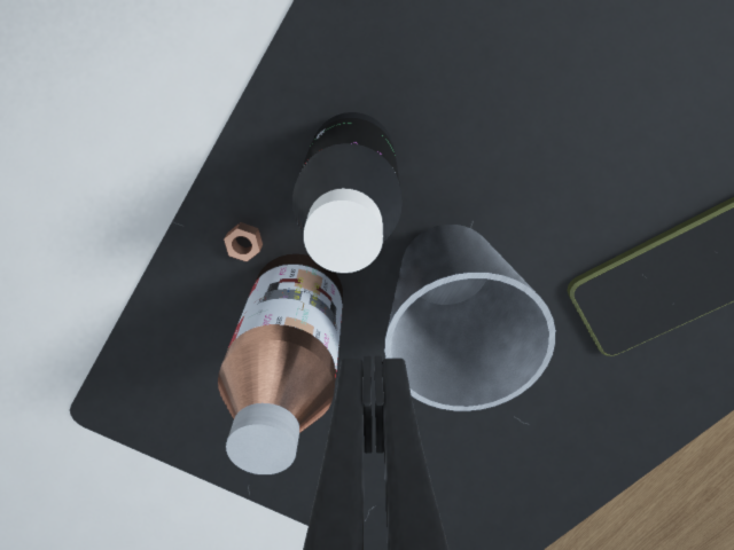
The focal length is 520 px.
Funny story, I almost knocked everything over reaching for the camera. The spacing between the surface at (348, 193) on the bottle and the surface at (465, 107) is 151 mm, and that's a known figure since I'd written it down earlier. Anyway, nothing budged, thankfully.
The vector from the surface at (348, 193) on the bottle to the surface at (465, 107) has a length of 151 mm.
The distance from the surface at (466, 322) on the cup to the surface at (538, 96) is 168 mm.
